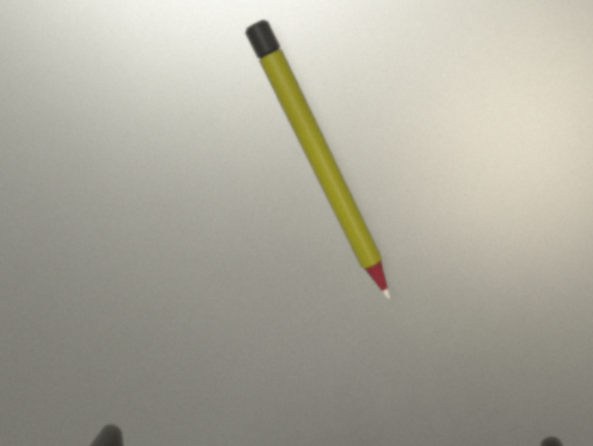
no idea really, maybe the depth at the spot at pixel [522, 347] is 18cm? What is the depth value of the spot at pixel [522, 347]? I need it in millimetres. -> 234 mm
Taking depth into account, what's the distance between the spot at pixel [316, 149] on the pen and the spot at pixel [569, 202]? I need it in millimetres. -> 94 mm
